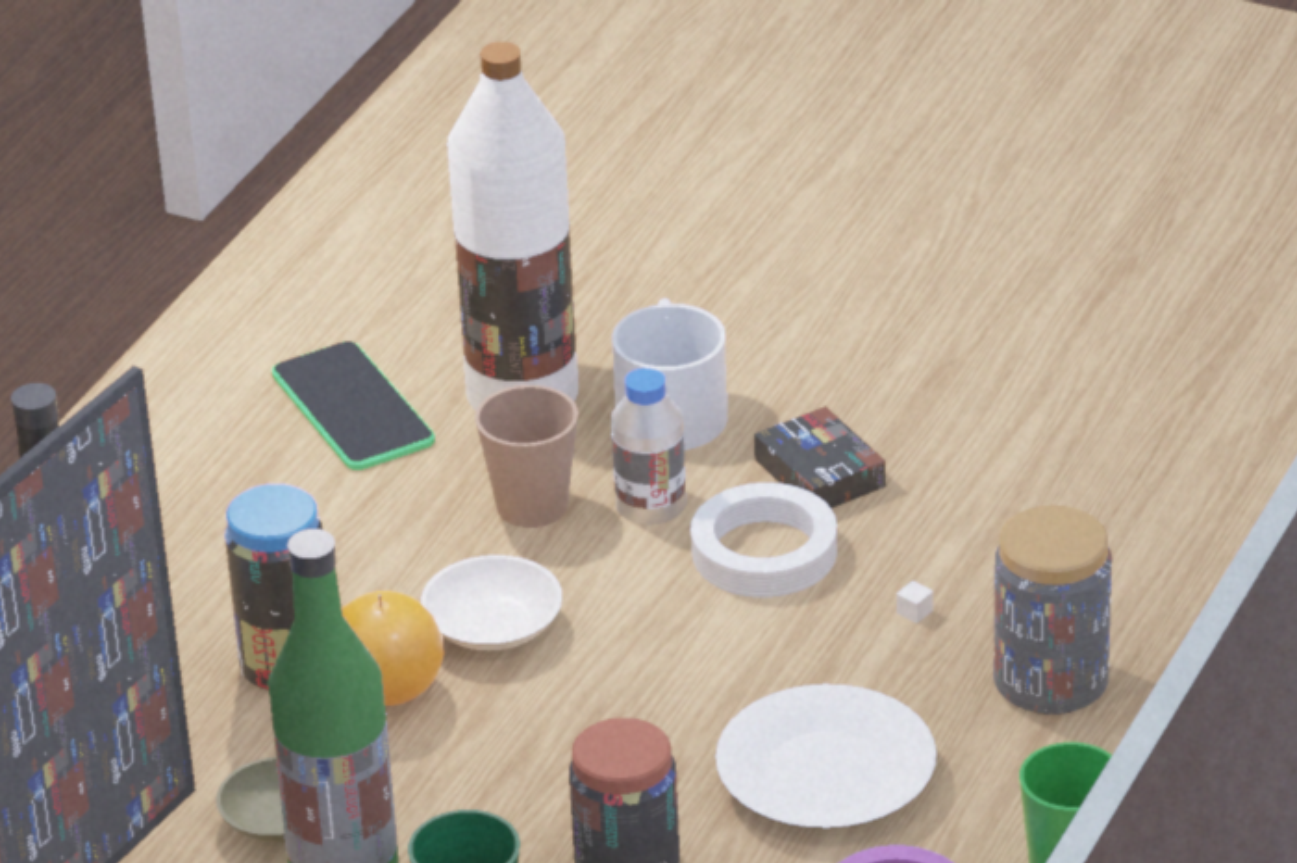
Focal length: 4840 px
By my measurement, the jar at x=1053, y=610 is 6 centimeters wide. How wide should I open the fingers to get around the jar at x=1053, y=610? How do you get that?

Physical span ≈ 6.0 cm, as given
There's nothing to calculate: the width is 6.0 cm.
